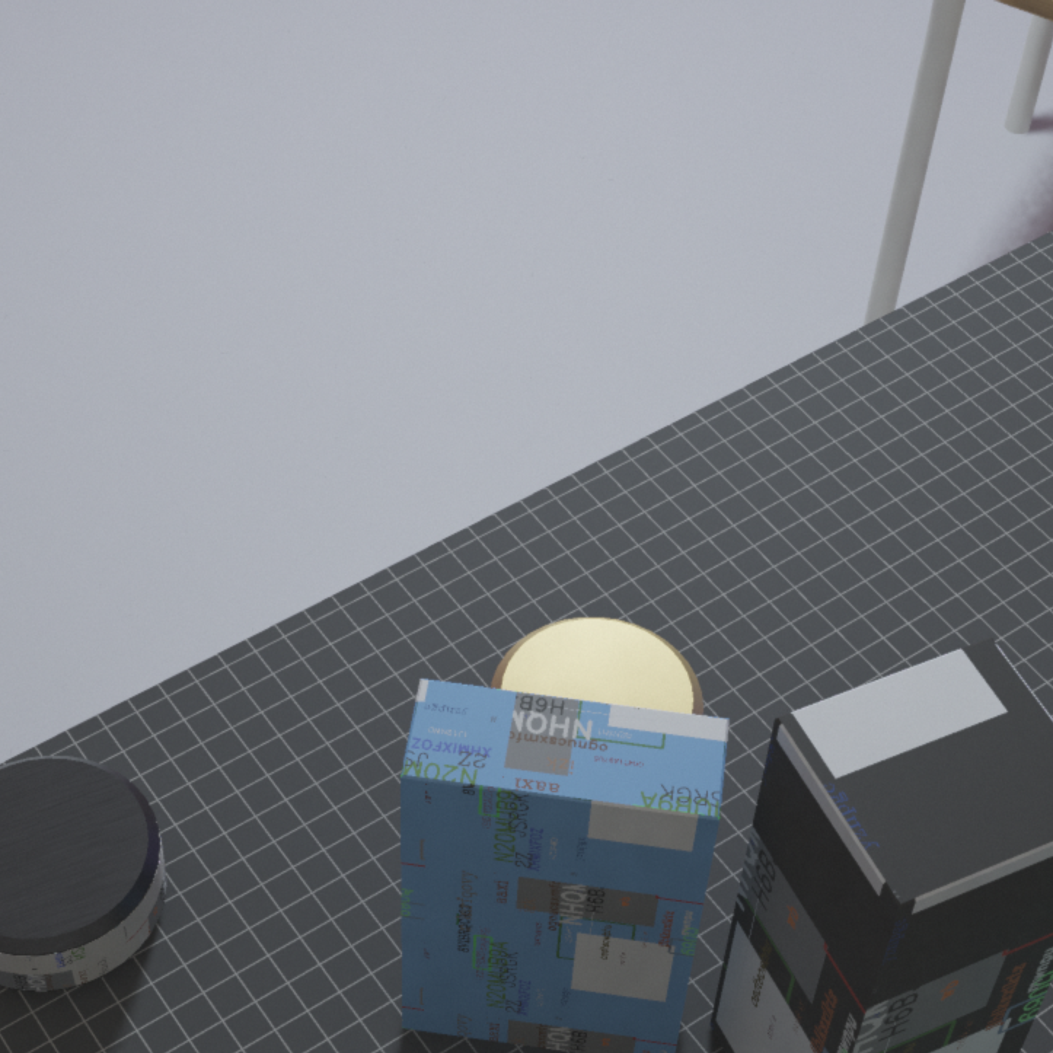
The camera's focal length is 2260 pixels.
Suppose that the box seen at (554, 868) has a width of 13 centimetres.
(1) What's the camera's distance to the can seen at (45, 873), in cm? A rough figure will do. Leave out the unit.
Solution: 108
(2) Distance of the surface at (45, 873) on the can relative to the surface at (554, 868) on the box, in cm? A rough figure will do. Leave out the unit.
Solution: 27
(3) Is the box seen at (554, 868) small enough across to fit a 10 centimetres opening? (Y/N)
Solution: N
